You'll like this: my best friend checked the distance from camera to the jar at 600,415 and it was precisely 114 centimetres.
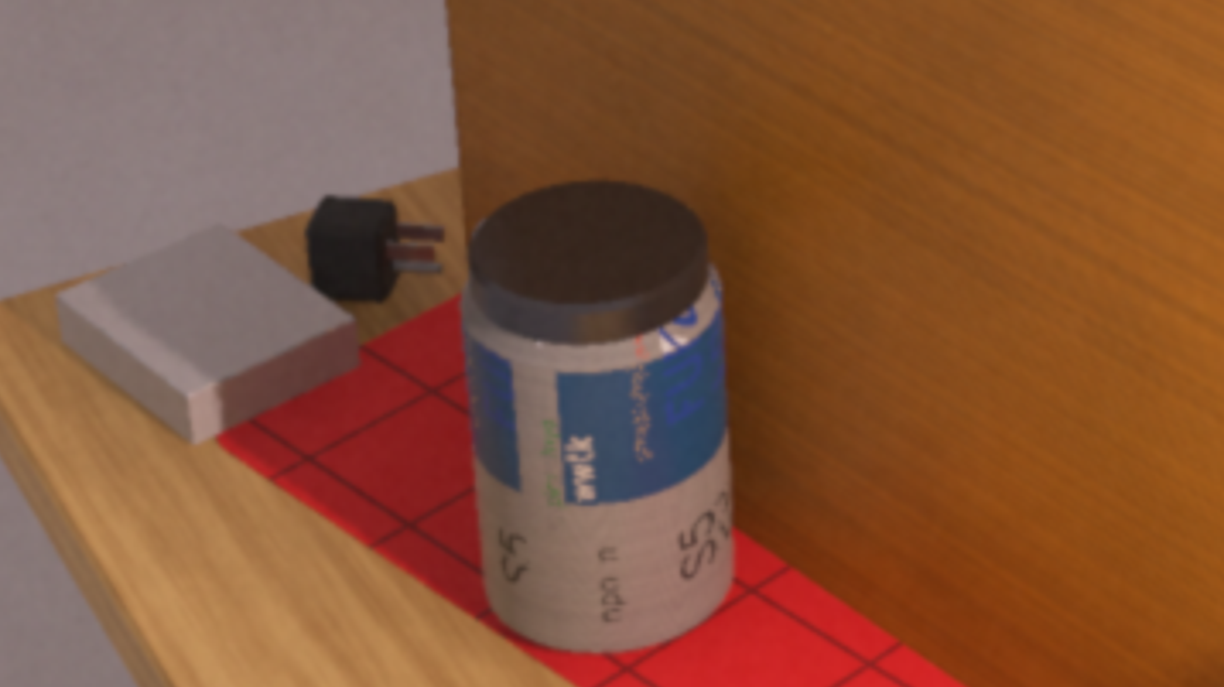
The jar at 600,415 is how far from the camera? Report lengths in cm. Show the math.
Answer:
Depth = 114.0 cm (given)
Answer: 114.0 cm
